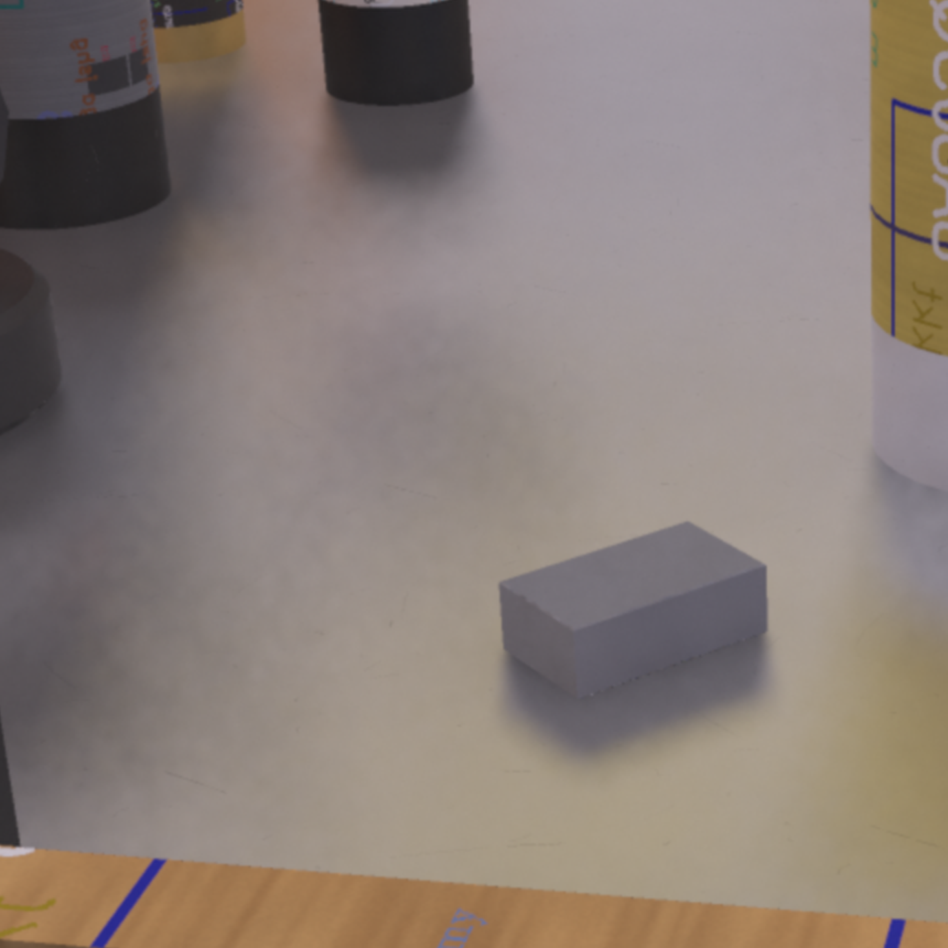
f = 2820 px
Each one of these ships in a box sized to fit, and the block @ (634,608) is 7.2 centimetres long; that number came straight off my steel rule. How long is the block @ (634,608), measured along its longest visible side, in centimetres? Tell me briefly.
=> It's 7.2 centimetres long.
